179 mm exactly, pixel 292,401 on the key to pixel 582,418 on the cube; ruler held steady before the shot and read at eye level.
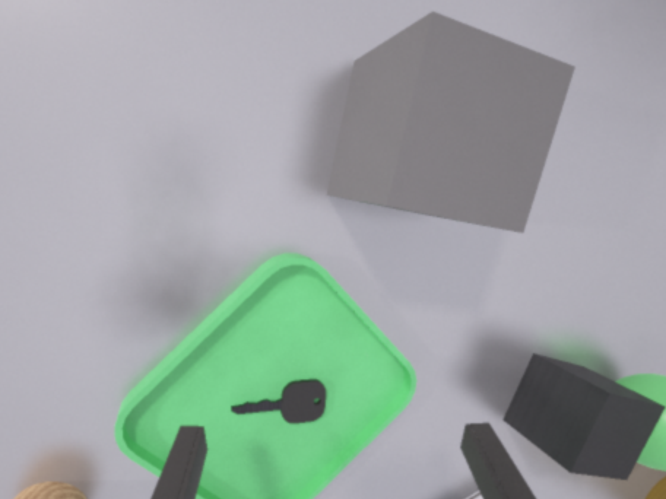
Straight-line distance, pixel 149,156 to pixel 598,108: 268 mm.
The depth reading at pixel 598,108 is 270 mm.
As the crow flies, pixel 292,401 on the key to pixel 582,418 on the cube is 179 mm.
